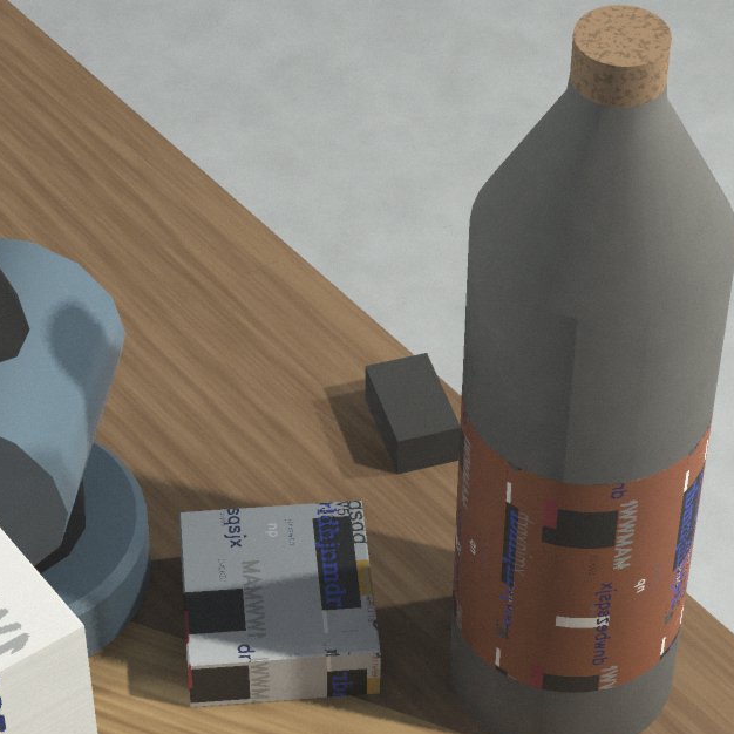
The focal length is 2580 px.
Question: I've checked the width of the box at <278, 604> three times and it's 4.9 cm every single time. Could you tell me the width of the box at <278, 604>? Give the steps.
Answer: Actual span = 4.9 cm, as given
So the width is 4.9 cm.
